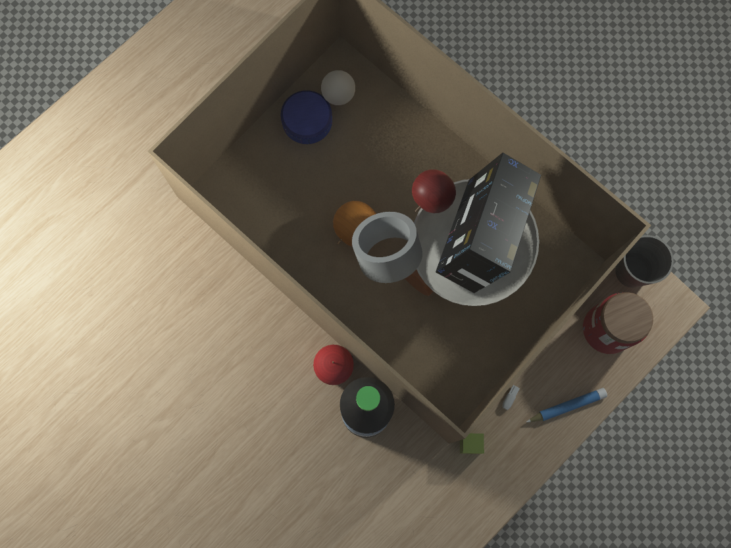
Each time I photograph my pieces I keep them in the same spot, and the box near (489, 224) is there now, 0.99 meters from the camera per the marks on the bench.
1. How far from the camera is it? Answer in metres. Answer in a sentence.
The depth is 0.99 meters.
